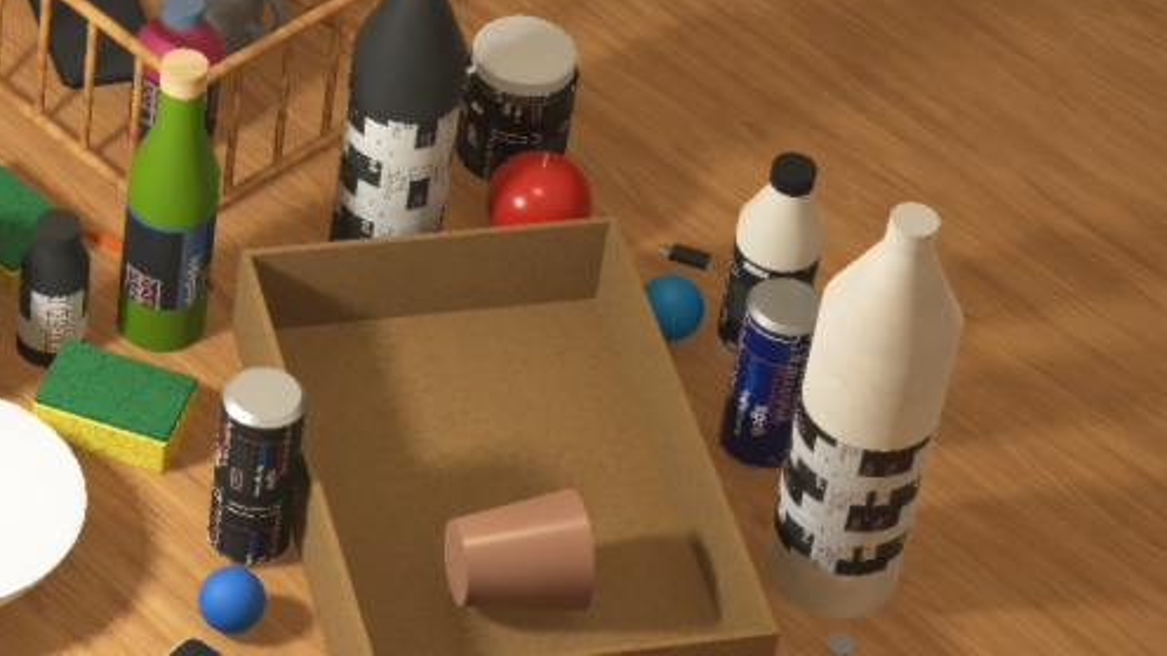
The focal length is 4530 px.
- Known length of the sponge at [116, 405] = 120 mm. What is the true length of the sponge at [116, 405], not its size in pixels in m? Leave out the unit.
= 0.12
